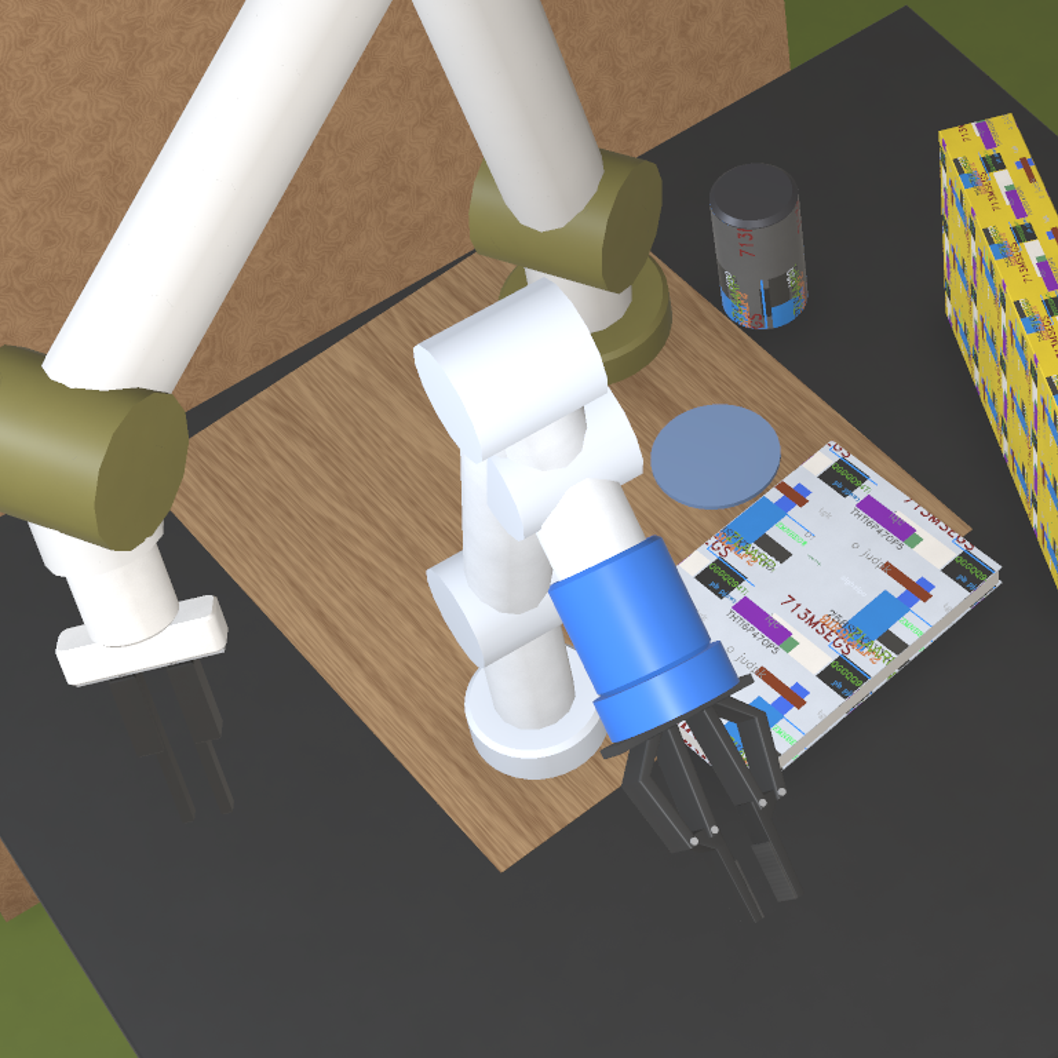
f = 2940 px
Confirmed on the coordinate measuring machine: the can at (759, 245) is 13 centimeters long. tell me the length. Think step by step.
Physical span ≈ 13.0 cm, as given
There's nothing to calculate: the length is 13.0 cm.
